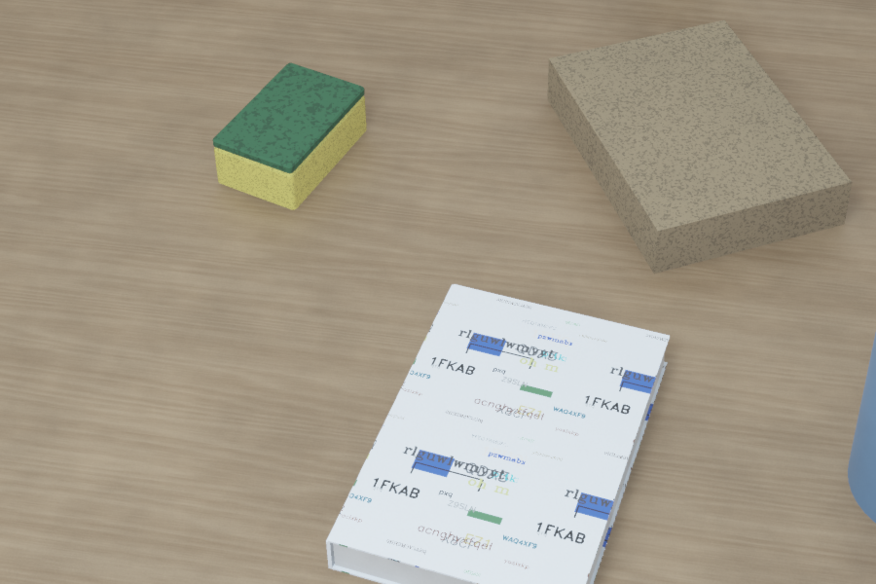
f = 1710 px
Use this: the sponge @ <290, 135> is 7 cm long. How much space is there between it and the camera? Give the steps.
Physical size: about 7.0 cm, as given
Opposite edges: (240, 190), (339, 79)
Size in the image = sqrt((339 - 240)^2 + (190 - 79)^2) = 149 px
Depth = focal length * physical size / size in the image = 1710 * 7.0 / 149 = 80.3 cm
